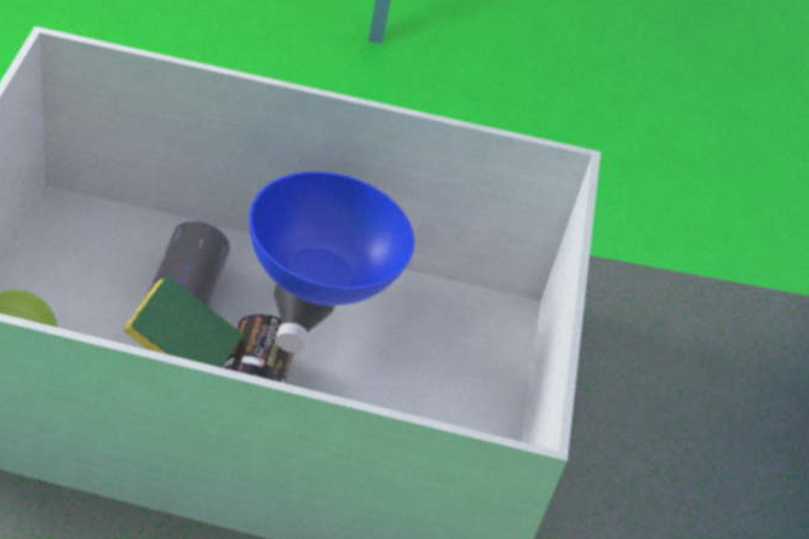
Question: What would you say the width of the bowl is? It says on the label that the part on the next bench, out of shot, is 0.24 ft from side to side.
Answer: 0.5 ft.

